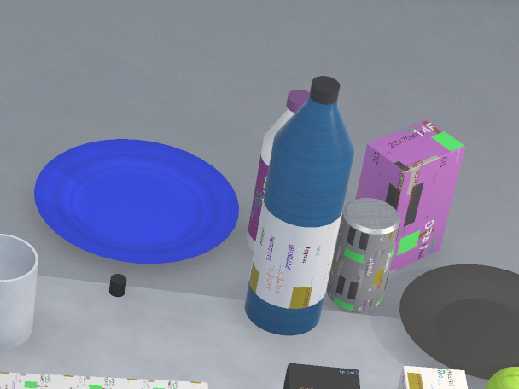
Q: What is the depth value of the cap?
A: 2.28 m
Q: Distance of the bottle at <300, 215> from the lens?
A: 2.17 m
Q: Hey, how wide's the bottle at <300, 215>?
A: 0.09 m
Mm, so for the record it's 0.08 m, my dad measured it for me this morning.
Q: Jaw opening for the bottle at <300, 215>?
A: 0.08 m
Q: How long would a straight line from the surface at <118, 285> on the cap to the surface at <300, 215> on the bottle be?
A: 0.23 m
